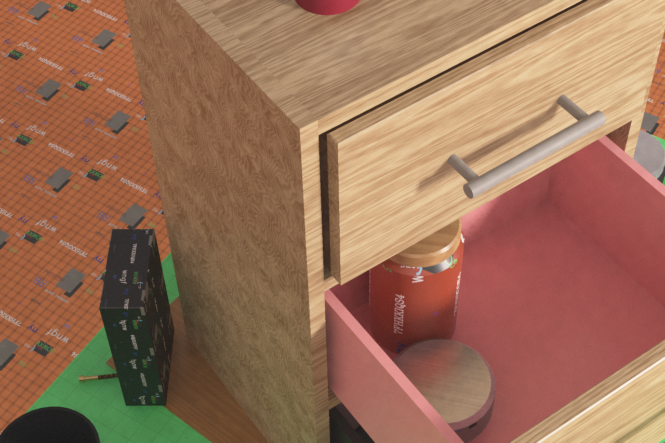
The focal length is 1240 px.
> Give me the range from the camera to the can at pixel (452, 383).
It's roughly 0.963 metres from the lens.
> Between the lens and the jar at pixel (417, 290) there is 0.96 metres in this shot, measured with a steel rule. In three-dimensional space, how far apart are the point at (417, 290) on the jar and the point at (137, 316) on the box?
0.281 metres
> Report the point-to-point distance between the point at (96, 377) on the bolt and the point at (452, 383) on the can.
It comes to 0.421 metres.
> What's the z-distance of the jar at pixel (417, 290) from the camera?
No need to estimate: it's 0.96 metres.
